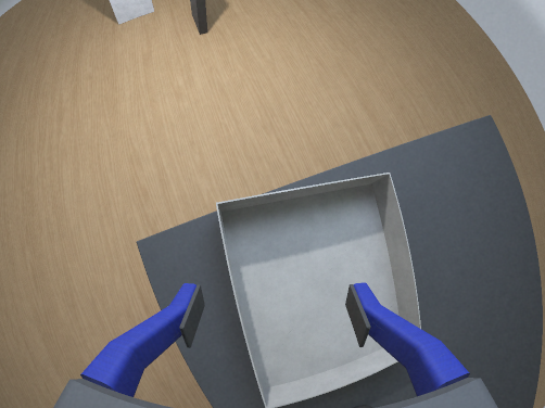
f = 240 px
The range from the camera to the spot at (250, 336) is 34 cm.
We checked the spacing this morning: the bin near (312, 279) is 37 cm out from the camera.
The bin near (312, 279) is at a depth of 37 cm.
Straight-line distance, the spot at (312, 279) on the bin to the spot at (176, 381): 101 cm.
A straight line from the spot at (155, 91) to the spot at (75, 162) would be 59 cm long.
